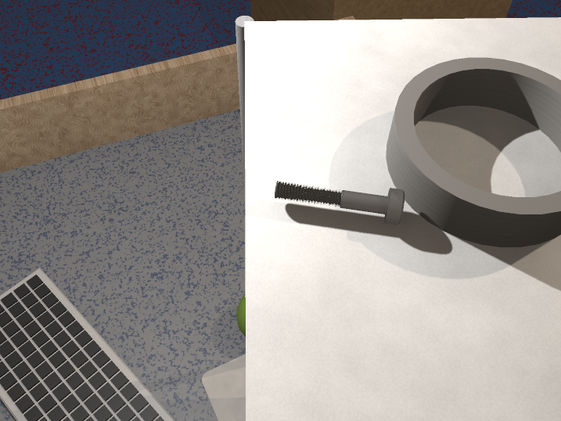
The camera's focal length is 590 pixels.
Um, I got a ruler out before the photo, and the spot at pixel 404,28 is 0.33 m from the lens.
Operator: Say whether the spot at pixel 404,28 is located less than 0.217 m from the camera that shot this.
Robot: no
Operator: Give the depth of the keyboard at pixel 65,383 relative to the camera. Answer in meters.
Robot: Depth: 0.712 m.
